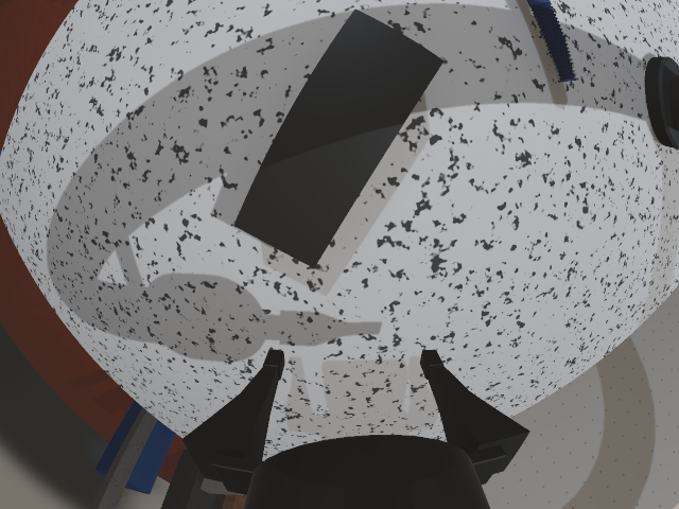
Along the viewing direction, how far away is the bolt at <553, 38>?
0.095 m
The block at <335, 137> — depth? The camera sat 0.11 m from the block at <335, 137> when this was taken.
0.11 m
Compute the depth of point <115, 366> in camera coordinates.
0.238 m
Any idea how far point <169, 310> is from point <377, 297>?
0.166 m
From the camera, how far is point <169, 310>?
0.196 m
